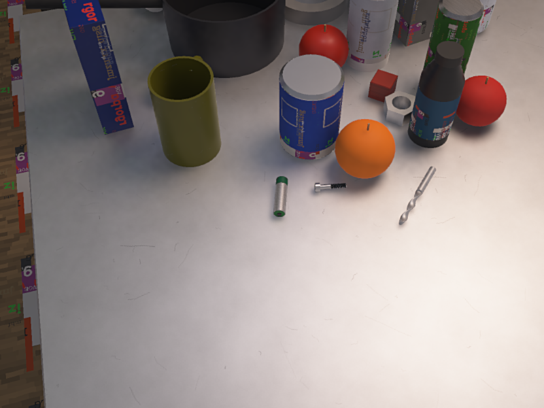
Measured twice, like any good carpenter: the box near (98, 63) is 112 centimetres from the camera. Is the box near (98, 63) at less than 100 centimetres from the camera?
no

